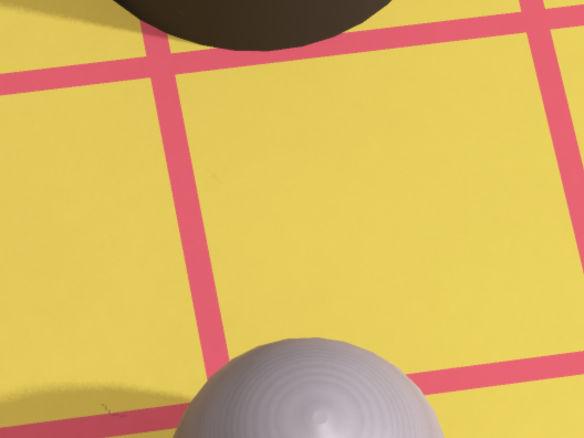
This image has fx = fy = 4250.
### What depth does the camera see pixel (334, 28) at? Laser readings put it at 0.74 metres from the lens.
0.74 metres

